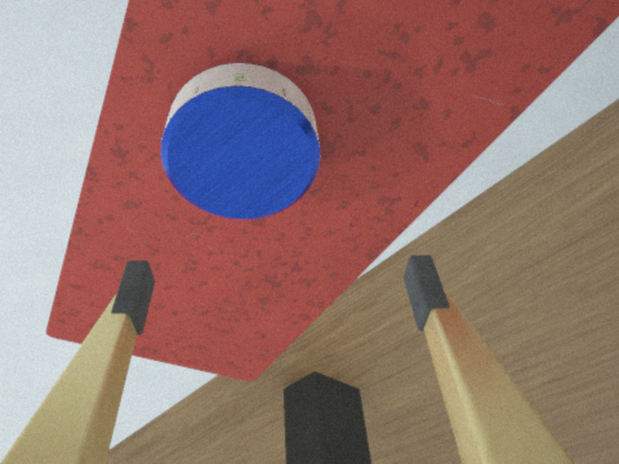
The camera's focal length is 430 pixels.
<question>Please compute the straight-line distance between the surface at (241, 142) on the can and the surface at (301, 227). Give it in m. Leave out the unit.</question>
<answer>0.107</answer>
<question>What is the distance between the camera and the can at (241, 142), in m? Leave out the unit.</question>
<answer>0.217</answer>
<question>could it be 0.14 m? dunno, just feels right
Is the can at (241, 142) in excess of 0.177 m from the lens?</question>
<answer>Yes</answer>
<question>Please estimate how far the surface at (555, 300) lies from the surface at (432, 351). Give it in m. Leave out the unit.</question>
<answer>1.737</answer>
